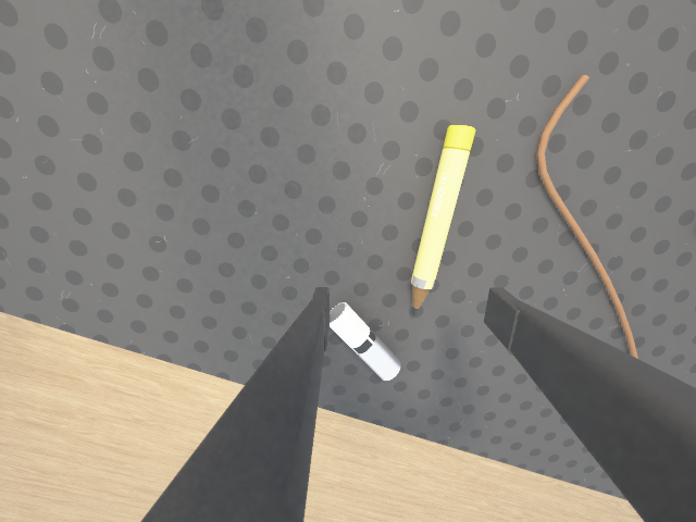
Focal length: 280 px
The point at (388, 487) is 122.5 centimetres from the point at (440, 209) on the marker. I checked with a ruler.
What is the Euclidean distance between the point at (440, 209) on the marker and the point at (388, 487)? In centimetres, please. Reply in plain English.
Measured in 3D, the distance from the point at (440, 209) on the marker to the point at (388, 487) is 122.5 centimetres.

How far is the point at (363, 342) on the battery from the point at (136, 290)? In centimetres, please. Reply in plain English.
Measured point to point, the point at (363, 342) on the battery and the point at (136, 290) are 12.9 centimetres apart.

